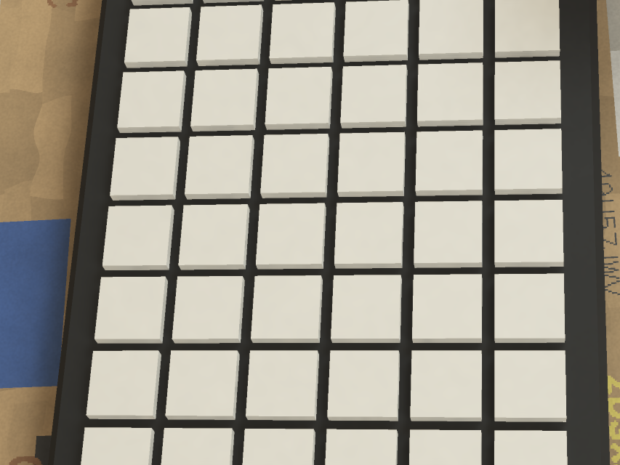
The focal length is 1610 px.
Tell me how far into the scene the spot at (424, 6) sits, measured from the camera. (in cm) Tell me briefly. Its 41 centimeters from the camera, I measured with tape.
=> Based on your figure, 41 centimeters.
